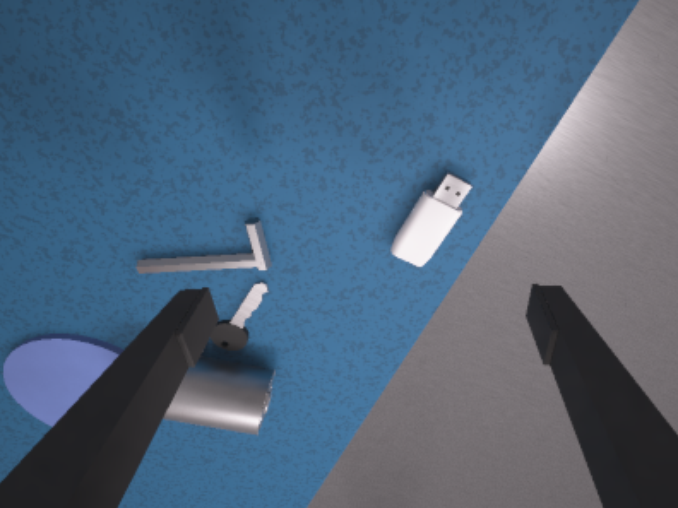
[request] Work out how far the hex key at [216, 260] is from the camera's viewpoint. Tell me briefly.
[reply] Its depth is about 203 millimeters.
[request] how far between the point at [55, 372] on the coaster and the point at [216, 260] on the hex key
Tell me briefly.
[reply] 131 millimeters or so.
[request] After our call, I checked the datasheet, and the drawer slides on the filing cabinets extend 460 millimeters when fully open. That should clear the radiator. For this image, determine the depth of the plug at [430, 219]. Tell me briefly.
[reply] That's 175 millimeters.
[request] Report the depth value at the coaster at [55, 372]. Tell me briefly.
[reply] I'd say 261 millimeters.
